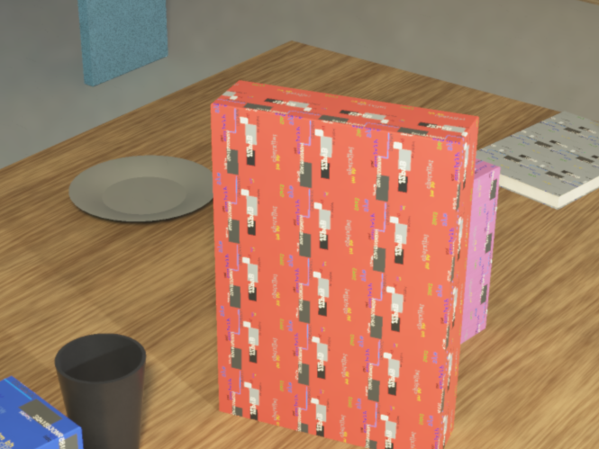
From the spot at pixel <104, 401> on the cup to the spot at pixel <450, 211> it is 11.9 inches.
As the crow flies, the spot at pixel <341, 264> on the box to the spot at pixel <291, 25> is 123.5 inches.
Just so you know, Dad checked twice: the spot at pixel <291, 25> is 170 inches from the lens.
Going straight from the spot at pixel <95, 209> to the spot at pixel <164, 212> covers 3.2 inches.
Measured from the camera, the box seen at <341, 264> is 41.6 inches away.
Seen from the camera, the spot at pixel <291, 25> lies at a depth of 170 inches.
